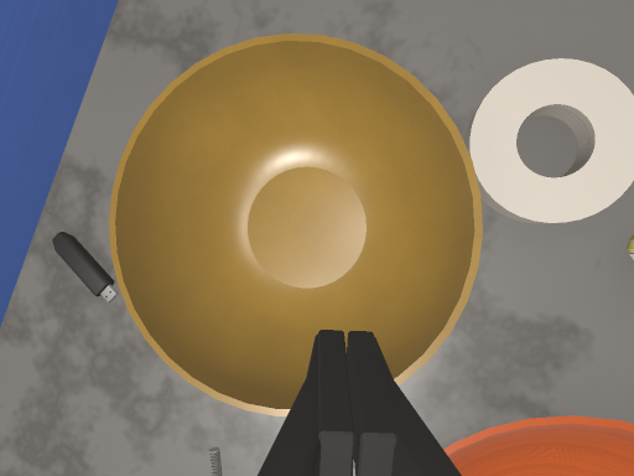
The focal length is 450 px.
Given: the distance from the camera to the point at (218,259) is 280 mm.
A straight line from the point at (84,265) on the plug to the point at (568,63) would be 314 mm long.
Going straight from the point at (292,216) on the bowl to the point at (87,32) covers 788 mm.
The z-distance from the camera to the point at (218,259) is 280 mm.
